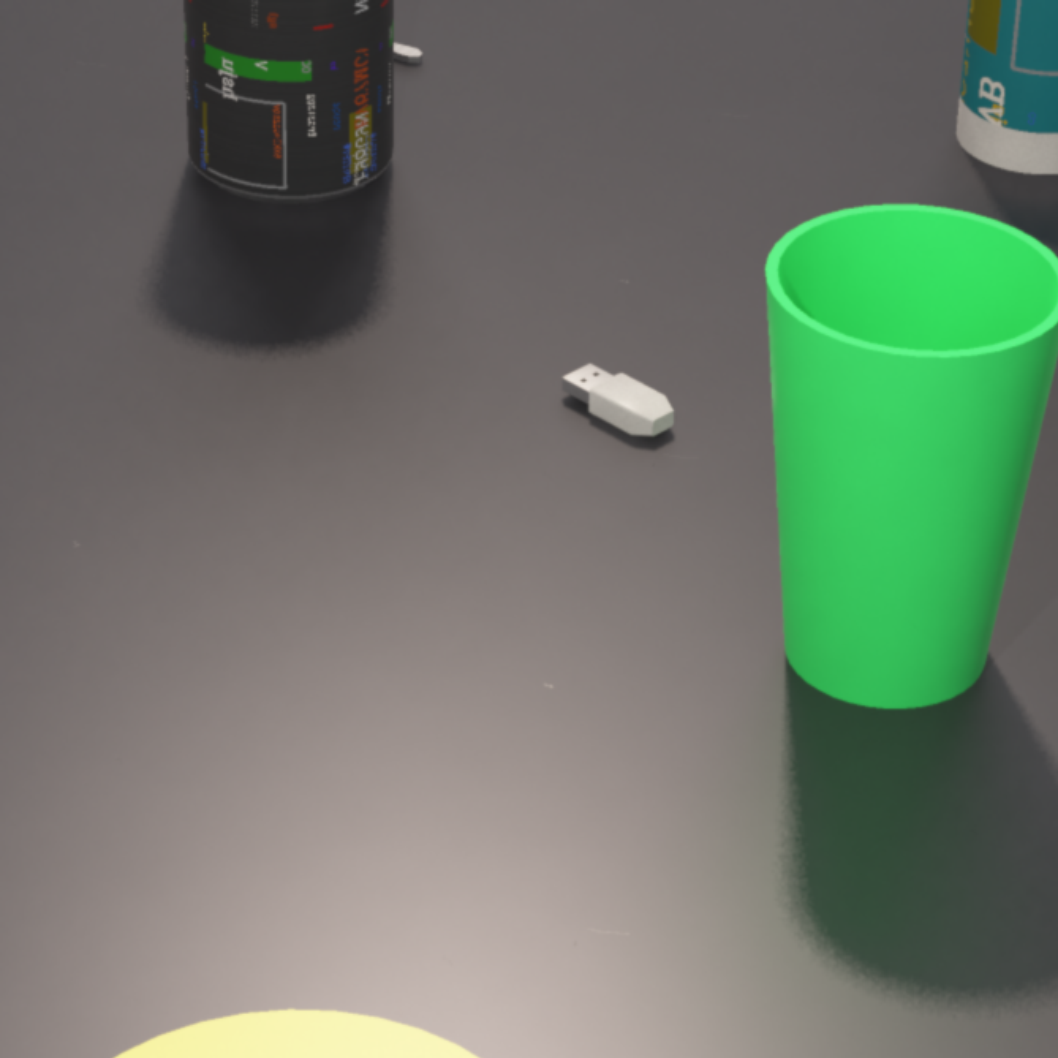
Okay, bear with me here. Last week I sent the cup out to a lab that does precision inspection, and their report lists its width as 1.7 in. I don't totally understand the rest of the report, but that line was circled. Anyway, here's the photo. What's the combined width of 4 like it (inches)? 6.8 in
